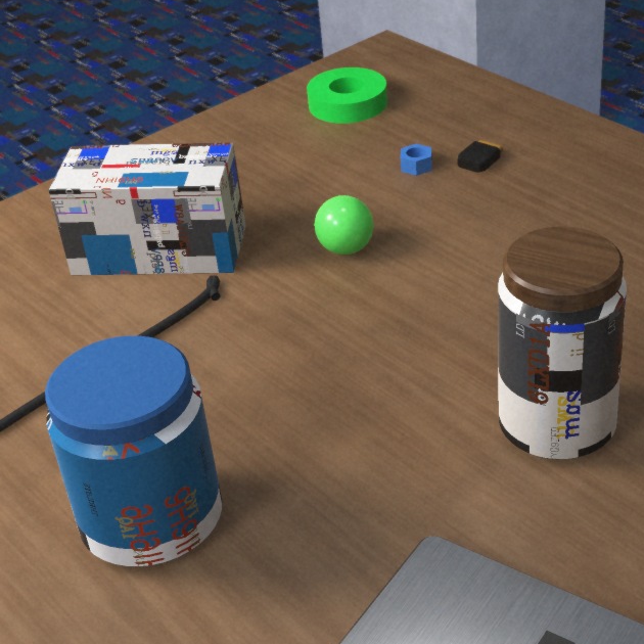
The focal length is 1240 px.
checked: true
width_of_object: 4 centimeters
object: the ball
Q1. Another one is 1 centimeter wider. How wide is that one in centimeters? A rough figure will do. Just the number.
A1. 5

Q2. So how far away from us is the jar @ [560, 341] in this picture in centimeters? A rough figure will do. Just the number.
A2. 65

